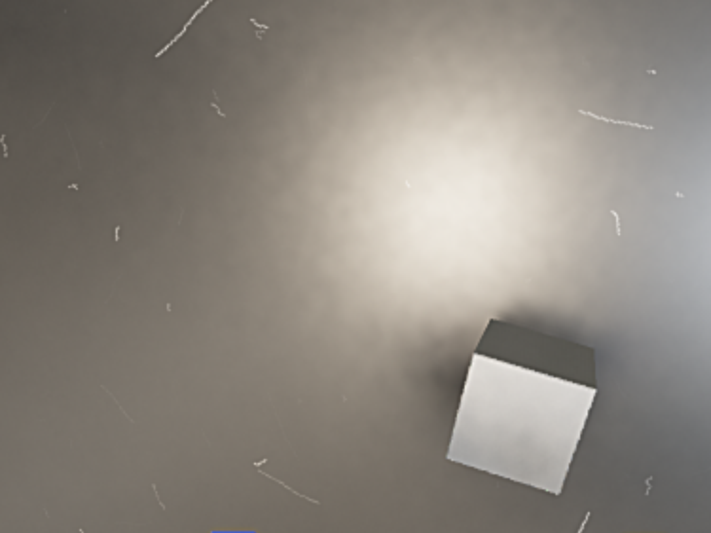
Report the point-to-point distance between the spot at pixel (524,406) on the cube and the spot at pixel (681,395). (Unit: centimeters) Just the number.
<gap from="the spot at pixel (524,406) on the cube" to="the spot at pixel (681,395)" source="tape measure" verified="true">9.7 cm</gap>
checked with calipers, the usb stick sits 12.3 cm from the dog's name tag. 9.7
